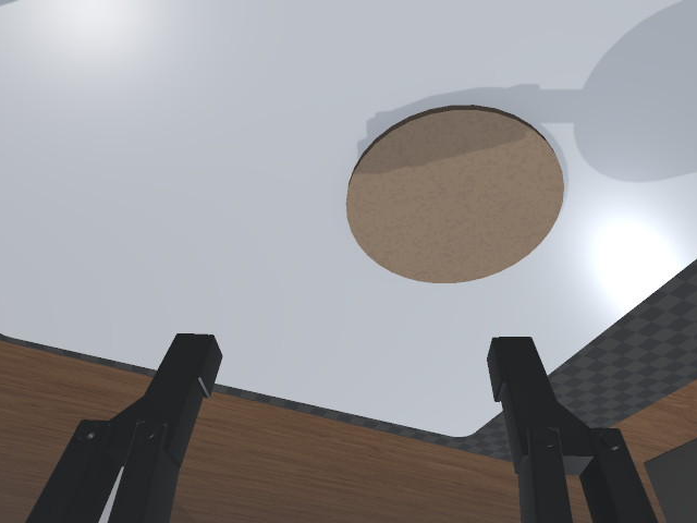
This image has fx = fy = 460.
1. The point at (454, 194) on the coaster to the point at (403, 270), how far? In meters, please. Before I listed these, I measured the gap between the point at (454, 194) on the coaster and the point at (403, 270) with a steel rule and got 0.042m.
0.042m
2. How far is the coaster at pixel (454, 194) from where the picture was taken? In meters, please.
0.16m
